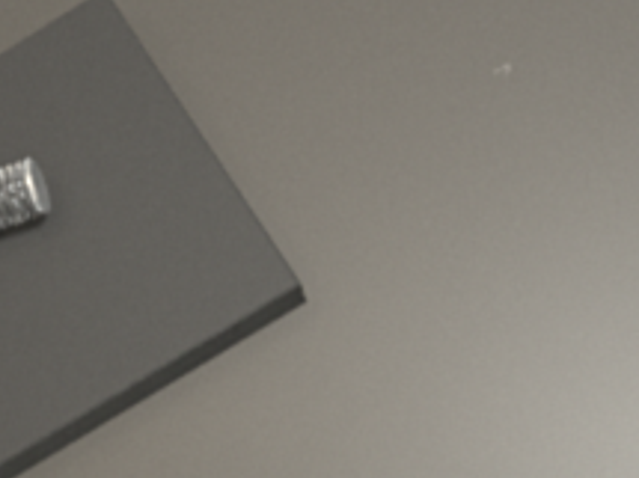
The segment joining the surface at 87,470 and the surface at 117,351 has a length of 0.043 m.
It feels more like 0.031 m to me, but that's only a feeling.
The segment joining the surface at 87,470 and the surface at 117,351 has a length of 0.043 m.
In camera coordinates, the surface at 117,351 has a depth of 0.306 m.
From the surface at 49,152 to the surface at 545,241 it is 0.167 m.
